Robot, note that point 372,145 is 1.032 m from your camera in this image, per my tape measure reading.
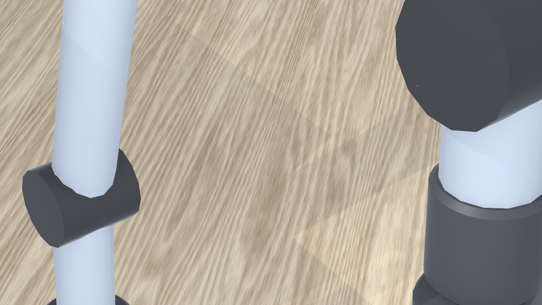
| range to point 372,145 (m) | 1.032 |
